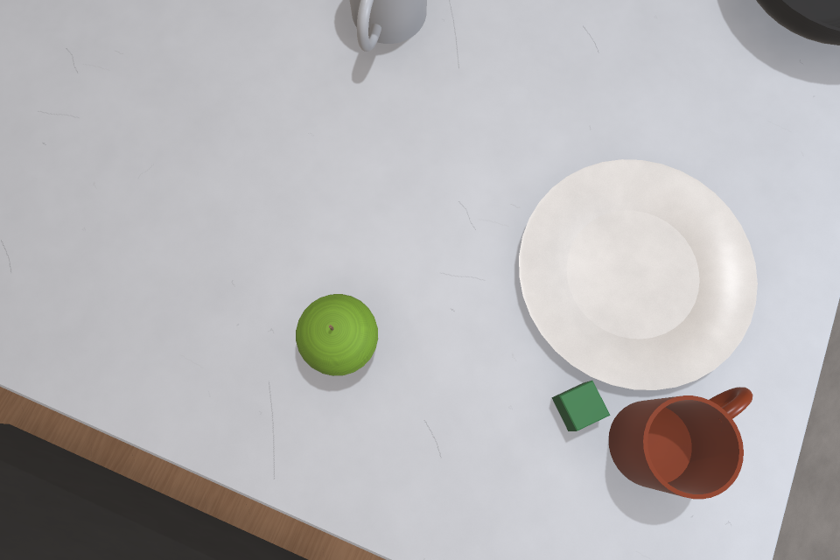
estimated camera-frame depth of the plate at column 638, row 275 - 521 mm
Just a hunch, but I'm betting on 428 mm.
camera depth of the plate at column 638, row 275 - 521 mm
